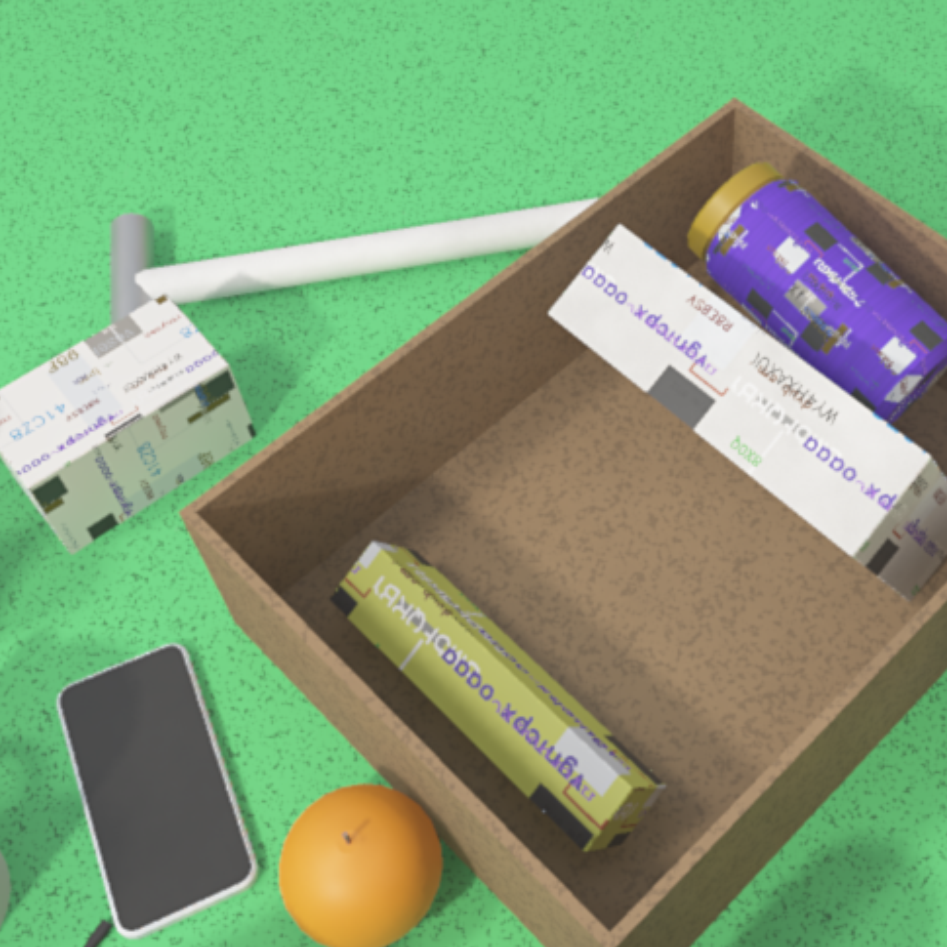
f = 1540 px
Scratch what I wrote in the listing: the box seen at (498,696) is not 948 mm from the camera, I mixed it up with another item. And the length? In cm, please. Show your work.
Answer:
Distance from the camera: about 77.6 cm
Opposite edges: (362, 558), (632, 826)
Apparent size = sqrt((632 - 362)^2 + (826 - 558)^2) = 380 px
True size = distance from the camera * apparent size / focal length = 77.6 * 380 / 1540 = 19.1 cm
